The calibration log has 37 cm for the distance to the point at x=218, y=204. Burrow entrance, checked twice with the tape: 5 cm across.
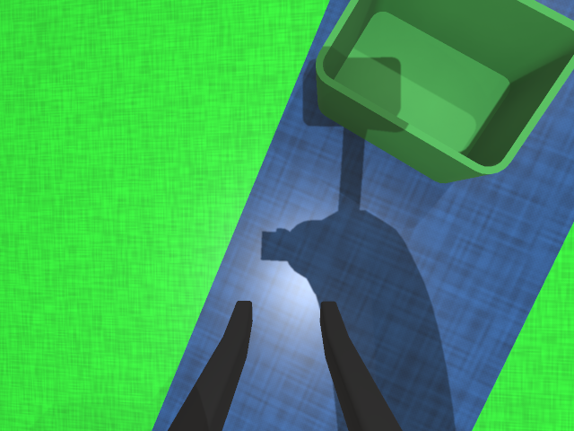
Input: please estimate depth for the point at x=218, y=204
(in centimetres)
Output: 37 cm from the camera.
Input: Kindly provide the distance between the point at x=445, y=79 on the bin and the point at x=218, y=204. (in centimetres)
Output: 27.6 cm
